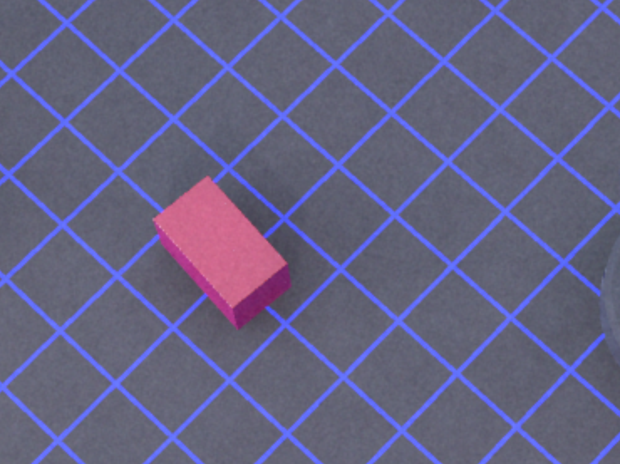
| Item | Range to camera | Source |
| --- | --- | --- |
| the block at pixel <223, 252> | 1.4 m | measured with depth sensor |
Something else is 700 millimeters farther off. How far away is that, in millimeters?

2100 millimeters.

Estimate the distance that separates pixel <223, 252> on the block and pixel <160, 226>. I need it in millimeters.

48 millimeters.

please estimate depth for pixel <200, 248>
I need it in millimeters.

1402 millimeters.

